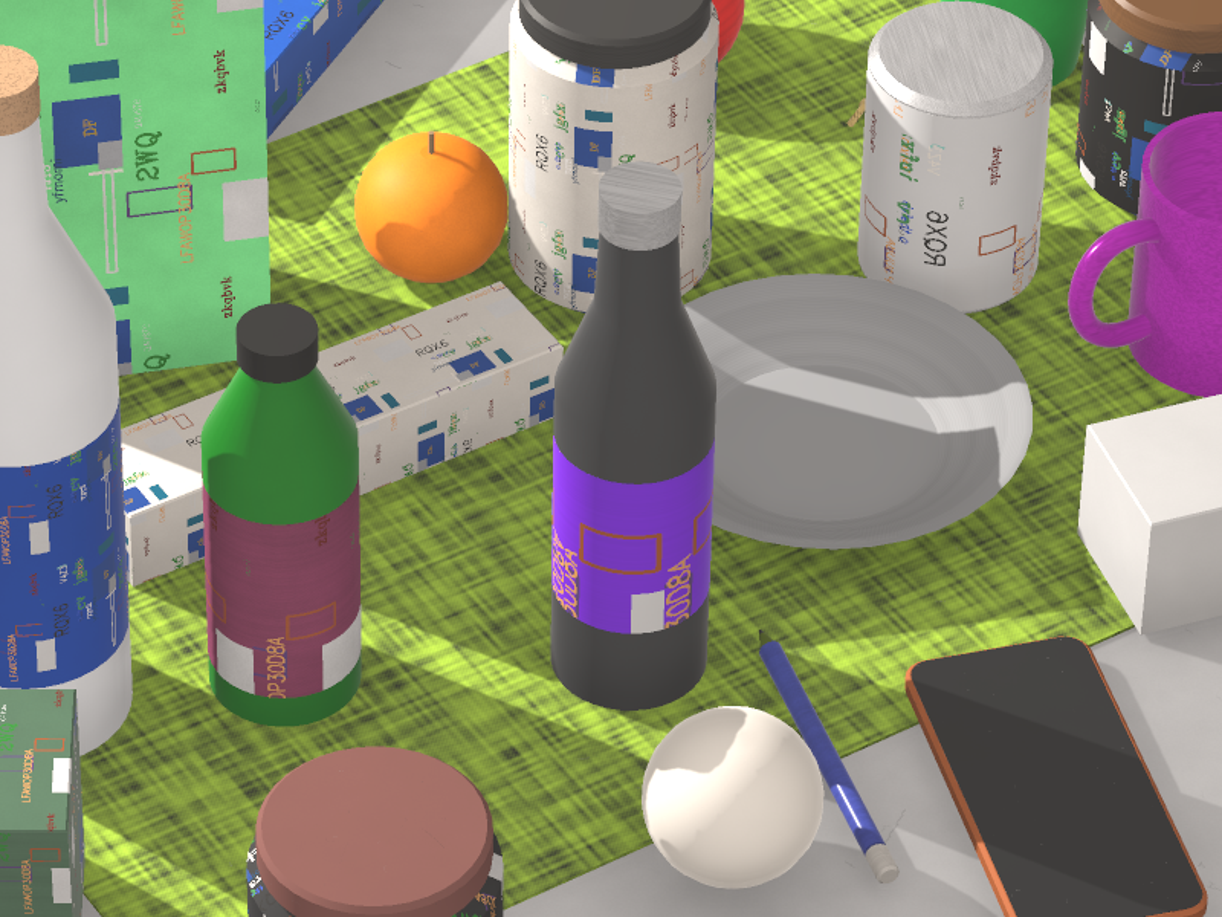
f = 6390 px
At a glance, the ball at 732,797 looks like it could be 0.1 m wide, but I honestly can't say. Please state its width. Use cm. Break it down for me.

Depth ≈ 232.5 cm
Opposite edges: (668, 861), (797, 732)
Span in the image = sqrt((797 - 668)^2 + (861 - 732)^2) = 182 px
Physical span = depth * span in the image / focal length = 232.5 * 182 / 6390 = 6.6 cm
